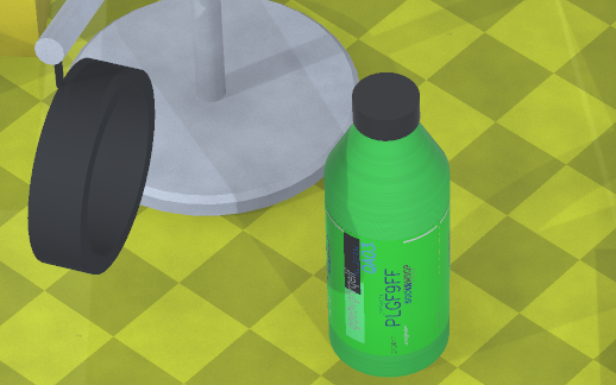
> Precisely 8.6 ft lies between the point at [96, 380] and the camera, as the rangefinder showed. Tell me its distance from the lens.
8.6 ft
